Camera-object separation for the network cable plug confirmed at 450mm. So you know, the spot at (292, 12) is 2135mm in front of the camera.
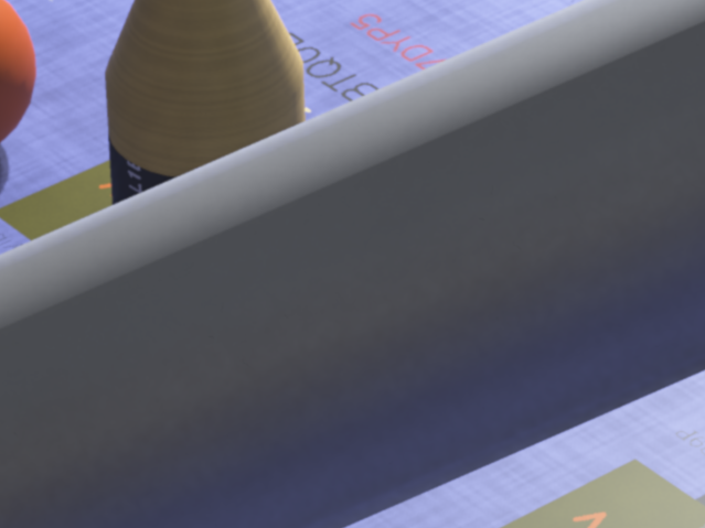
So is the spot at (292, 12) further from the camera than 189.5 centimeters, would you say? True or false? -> true
